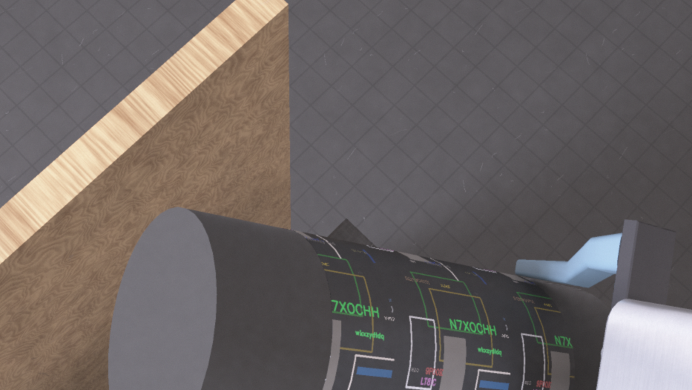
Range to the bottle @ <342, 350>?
Approximately 10.4 inches.
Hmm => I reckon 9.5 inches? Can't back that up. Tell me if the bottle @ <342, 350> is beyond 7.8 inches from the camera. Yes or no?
Yes.
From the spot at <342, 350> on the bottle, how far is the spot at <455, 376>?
Approximately 1.9 inches.
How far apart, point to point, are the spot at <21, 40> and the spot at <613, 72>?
Approximately 45.3 inches.
